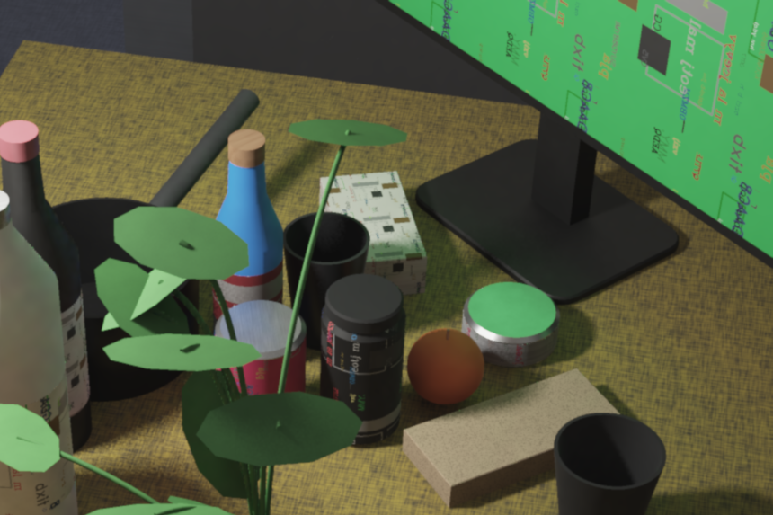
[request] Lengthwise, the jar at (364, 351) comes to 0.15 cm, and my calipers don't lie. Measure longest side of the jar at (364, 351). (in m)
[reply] Roughly 0.15 m. The 0.15 cm figure must have the wrong number or unit.
